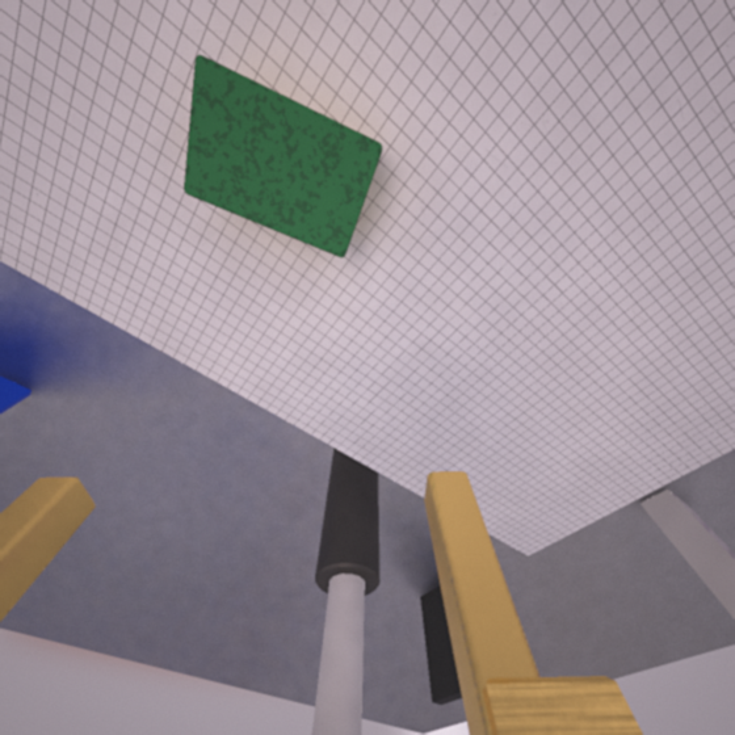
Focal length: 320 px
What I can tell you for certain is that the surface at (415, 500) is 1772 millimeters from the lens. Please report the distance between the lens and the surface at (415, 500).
1772 millimeters

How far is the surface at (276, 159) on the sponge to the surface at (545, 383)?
271 millimeters

